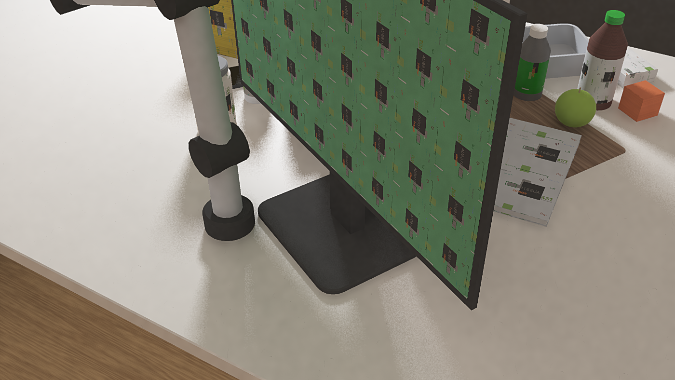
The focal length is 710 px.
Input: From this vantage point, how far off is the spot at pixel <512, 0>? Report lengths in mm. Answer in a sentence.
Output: Seen from the camera, the spot at pixel <512, 0> lies at a depth of 1731 mm.
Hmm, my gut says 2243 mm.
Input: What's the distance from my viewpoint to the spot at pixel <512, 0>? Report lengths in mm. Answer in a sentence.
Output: The spot at pixel <512, 0> is at a depth of 1731 mm.
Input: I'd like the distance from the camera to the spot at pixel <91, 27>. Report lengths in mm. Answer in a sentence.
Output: Measured from the camera, the spot at pixel <91, 27> is 1565 mm away.
